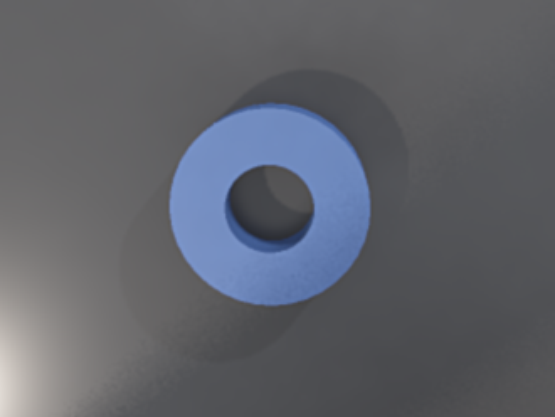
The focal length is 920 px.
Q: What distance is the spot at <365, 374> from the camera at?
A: About 35.6 centimetres
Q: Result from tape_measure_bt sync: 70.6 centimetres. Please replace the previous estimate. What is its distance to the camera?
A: 70.6 centimetres
